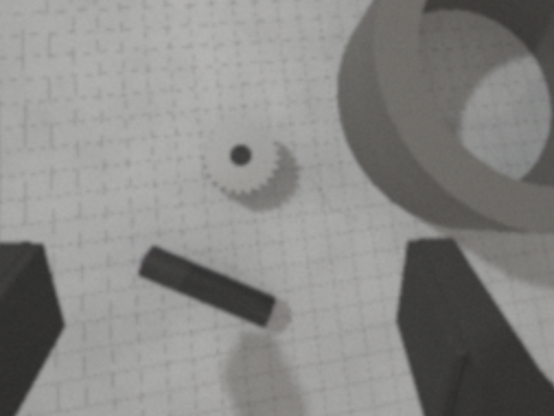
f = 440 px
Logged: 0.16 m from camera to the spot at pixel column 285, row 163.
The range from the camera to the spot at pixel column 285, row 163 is 0.16 m.
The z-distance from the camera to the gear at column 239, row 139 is 0.146 m.
